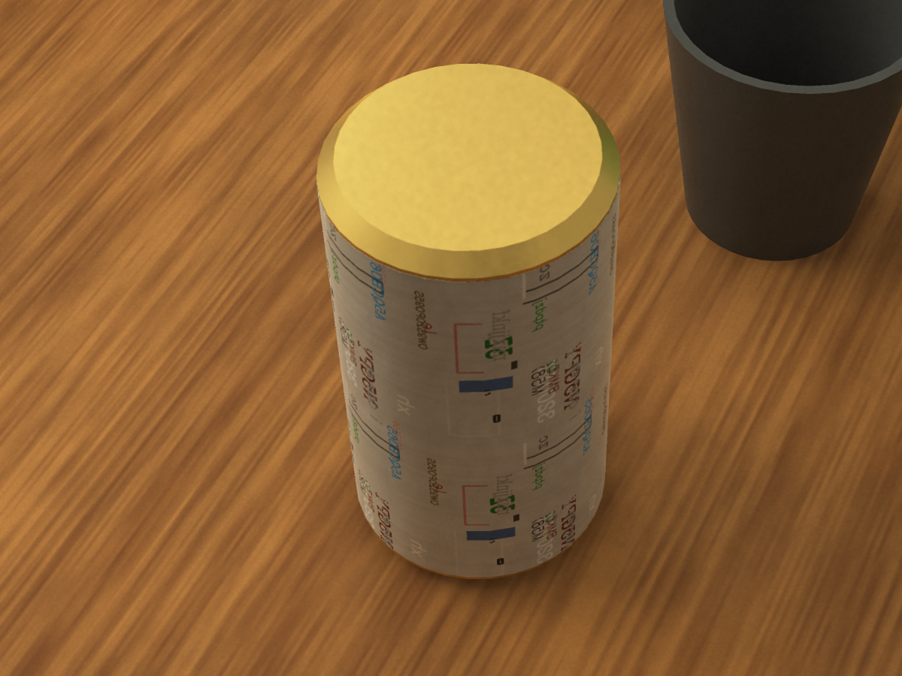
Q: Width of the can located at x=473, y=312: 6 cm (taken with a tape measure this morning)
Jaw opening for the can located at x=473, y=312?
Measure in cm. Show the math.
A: Physical size = 6.0 cm (your figure)
So the width is 6.0 cm.
